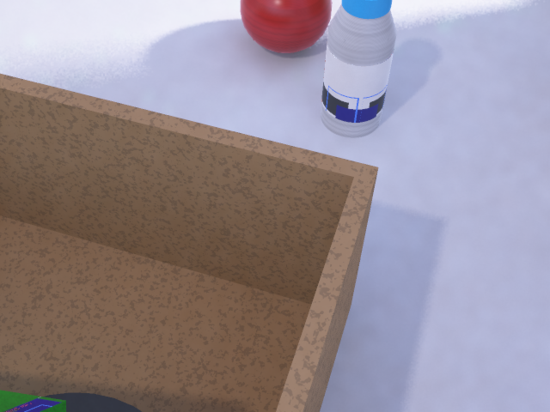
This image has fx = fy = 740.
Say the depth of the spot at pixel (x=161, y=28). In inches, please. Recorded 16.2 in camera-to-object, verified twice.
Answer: 16.2 in
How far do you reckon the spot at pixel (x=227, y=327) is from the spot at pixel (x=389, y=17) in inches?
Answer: ~5.9 in
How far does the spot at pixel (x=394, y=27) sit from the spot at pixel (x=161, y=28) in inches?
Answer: ~5.7 in
